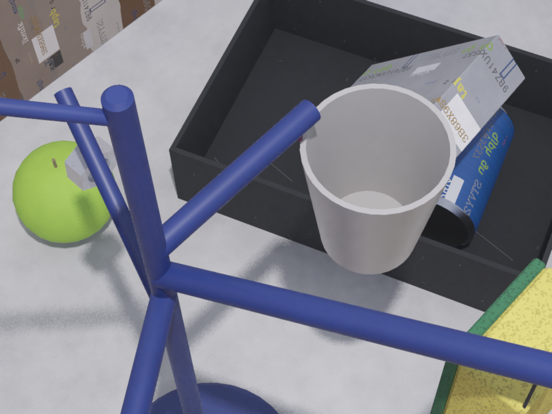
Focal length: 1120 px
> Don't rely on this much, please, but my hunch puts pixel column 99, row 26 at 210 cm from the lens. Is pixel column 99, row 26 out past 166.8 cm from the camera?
no
